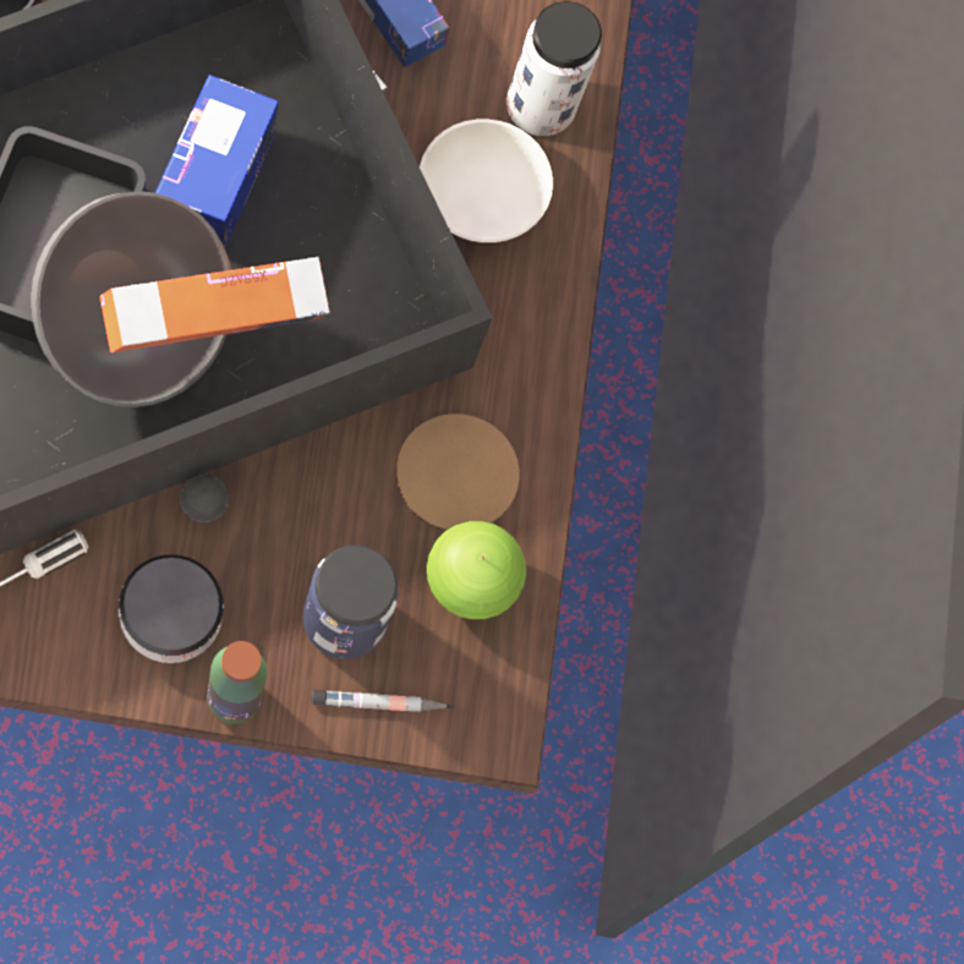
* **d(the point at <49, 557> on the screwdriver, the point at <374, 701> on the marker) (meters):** 0.29
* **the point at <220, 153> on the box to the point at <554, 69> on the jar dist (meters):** 0.28
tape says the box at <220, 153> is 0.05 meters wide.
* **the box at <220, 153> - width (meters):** 0.05
